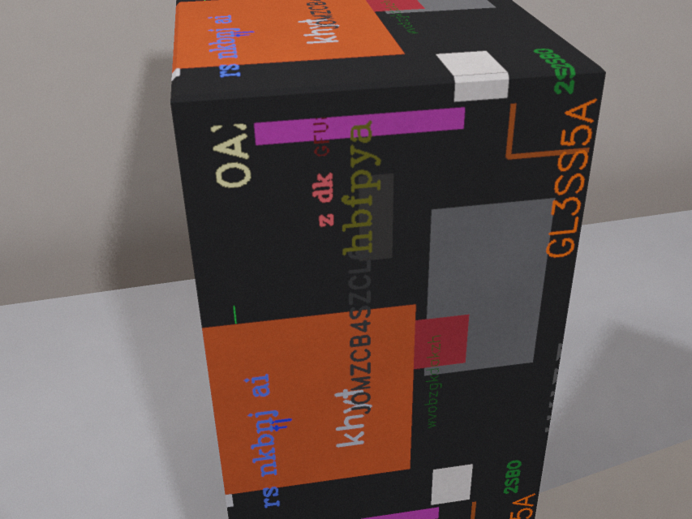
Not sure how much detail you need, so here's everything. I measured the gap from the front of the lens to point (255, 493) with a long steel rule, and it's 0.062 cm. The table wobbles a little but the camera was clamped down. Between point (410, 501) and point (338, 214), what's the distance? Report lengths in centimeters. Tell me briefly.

~7.3 cm

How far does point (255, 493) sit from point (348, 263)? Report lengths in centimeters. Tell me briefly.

Looks like 5.7 cm.

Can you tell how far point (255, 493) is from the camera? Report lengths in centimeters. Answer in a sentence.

It looks closer to 16.3 cm, so I'd double-check that 0.062 cm.

